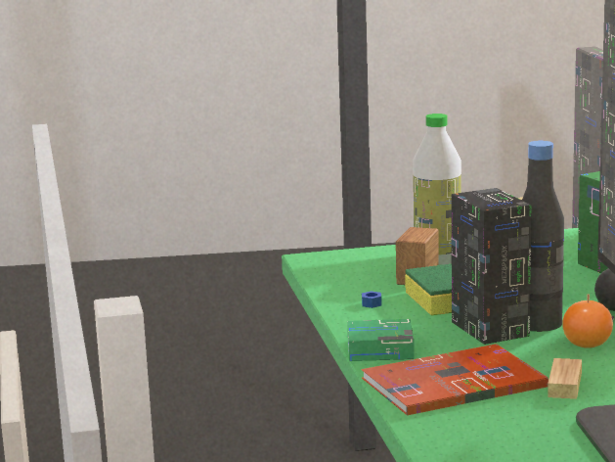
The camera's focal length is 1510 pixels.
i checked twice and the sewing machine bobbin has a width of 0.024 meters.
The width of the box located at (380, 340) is 0.08 meters.
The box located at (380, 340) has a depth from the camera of 1.78 meters.
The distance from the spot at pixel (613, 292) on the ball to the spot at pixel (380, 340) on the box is 0.32 meters.
